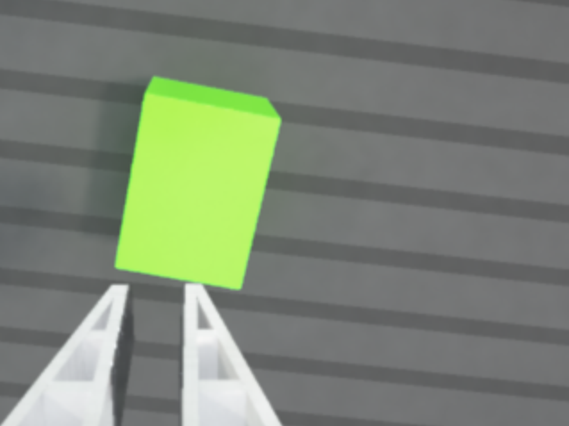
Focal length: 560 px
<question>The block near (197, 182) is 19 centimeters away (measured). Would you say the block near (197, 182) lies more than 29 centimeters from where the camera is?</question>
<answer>no</answer>
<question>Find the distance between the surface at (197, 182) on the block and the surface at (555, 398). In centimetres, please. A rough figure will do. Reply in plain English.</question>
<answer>I get 21 centimeters.</answer>
